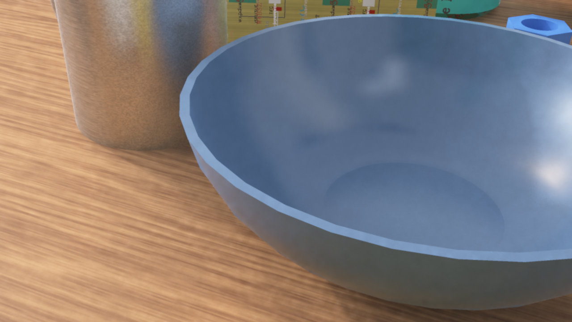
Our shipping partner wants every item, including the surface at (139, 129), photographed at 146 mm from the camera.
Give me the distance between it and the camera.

Its depth is about 252 mm.

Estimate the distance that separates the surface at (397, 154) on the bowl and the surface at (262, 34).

Somewhere around 73 mm.

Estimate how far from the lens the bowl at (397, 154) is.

Roughly 251 mm.

